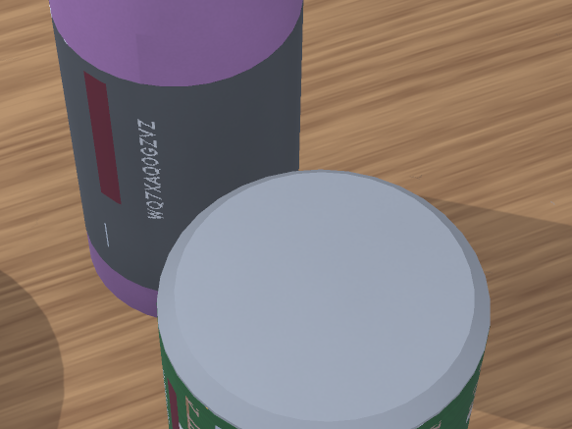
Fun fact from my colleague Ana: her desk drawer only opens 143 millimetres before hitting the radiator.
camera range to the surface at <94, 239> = 458 millimetres
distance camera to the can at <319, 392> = 325 millimetres
